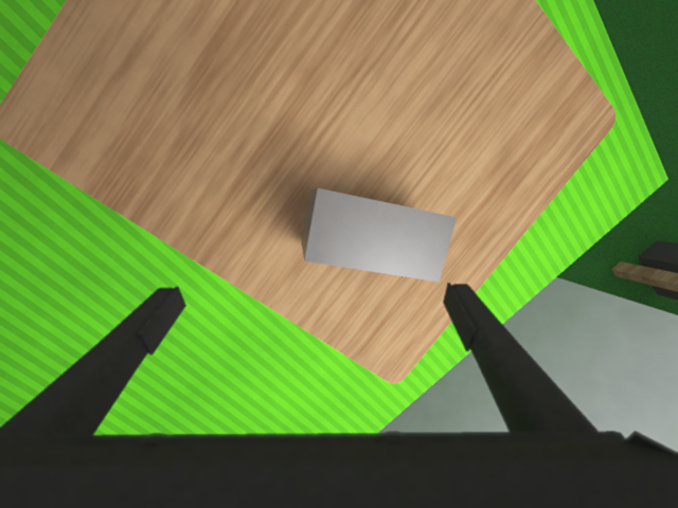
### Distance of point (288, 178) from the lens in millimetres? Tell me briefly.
254 mm from the camera.

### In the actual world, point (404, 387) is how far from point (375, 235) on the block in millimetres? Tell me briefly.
~218 mm

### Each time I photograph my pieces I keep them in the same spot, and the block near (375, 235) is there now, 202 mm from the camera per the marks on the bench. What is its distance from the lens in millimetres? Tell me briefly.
It's 202 mm.

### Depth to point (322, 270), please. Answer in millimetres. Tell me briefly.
That's 279 mm.

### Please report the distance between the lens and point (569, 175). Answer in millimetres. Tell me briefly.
That's 302 mm.

